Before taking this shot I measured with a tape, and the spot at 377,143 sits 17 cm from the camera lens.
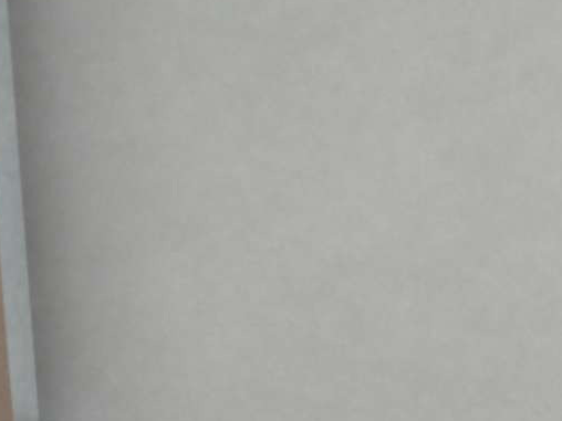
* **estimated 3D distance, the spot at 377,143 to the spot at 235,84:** 1 cm
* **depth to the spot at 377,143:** 17 cm
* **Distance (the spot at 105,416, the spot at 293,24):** 4 cm
